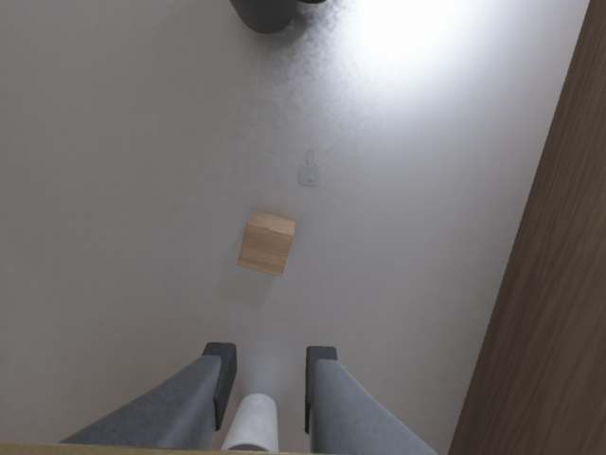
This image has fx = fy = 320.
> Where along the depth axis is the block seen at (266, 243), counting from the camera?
about 40cm
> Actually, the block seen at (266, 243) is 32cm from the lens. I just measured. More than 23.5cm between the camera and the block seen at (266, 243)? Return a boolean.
true
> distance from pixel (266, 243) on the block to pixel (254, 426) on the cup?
about 22.3cm
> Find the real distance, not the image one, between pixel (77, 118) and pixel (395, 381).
about 48cm
